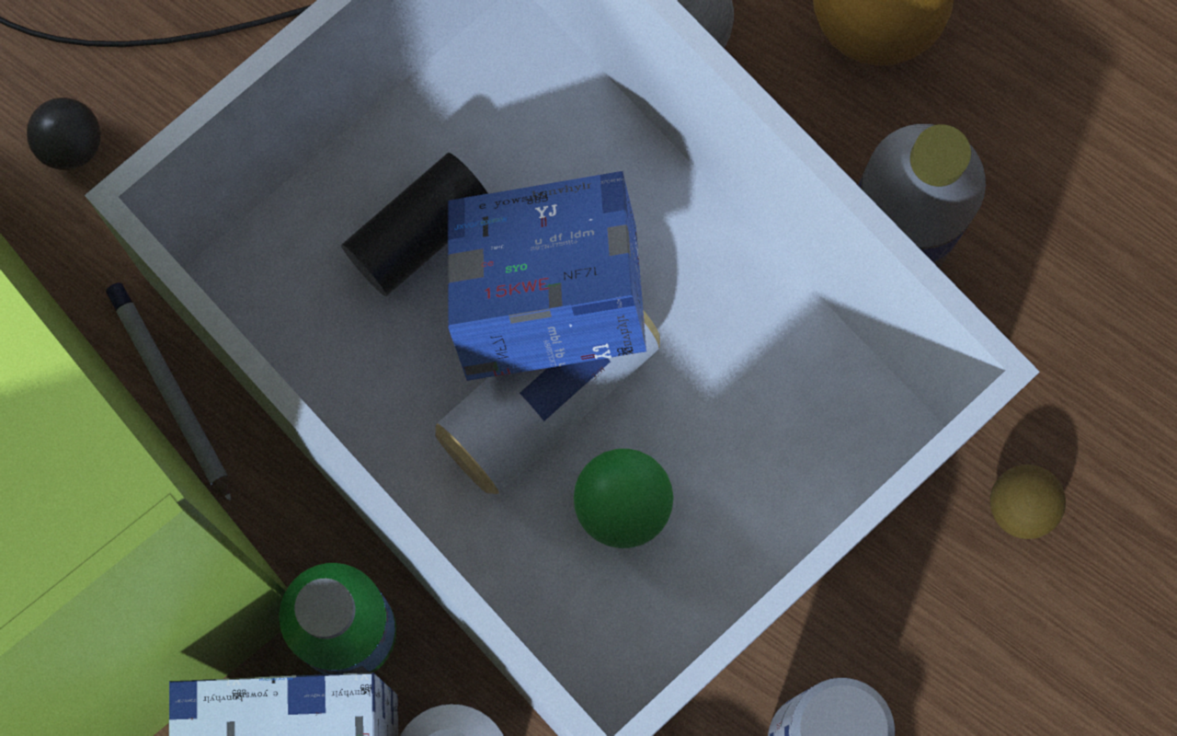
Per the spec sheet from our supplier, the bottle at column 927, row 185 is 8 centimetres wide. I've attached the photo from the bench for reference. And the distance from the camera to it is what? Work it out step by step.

Physical size ≈ 8.0 cm (your figure)
Opposite edges: (887, 137), (970, 221)
Size in pixels = √((970 - 887)² + (221 - 137)²) = 118 px
Focal length ≈ 2190 px
Distance = focal length · physical size / size in pixels = 2190 · 8.0 / 118 = 148.5 cm
